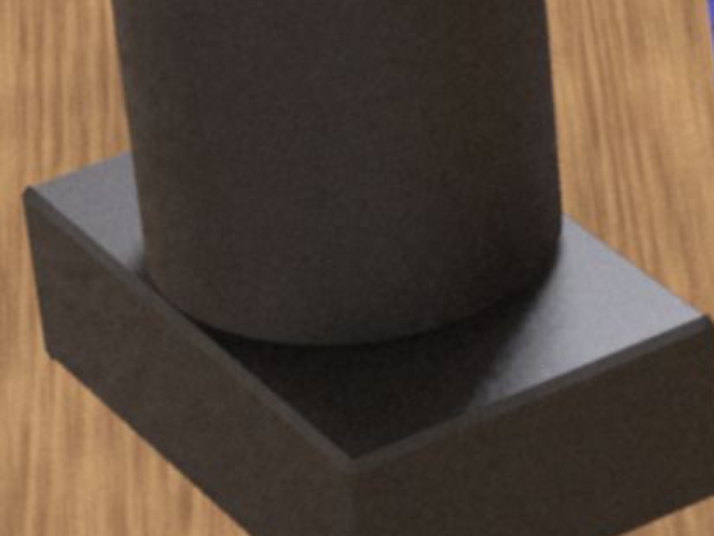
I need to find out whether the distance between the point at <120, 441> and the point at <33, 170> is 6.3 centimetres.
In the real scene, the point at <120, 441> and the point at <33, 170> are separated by 20.1 centimetres, point to point.
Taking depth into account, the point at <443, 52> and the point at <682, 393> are 6.2 centimetres apart.
